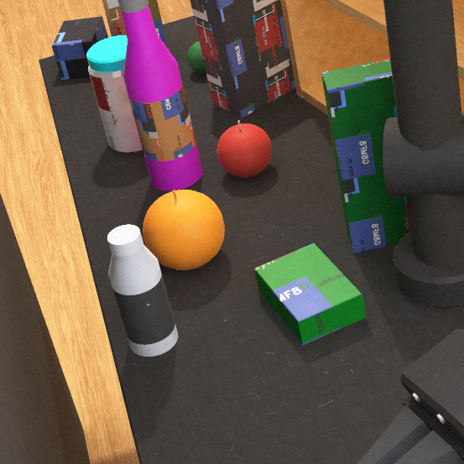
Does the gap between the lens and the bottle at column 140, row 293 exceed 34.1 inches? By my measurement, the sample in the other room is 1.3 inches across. yep
